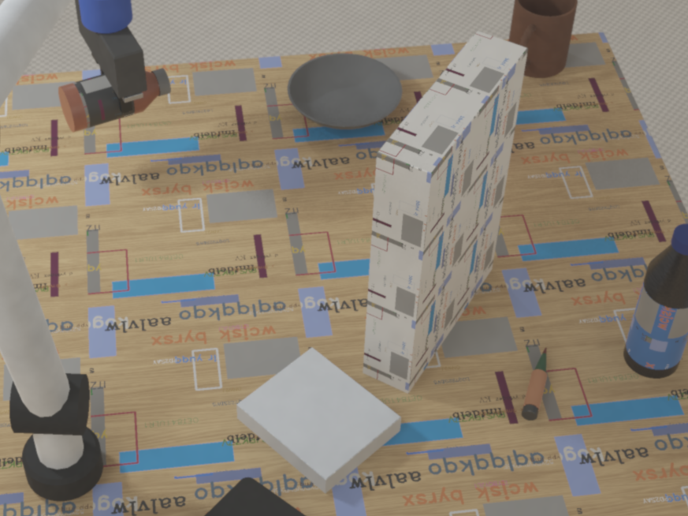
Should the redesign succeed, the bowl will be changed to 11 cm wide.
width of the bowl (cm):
14
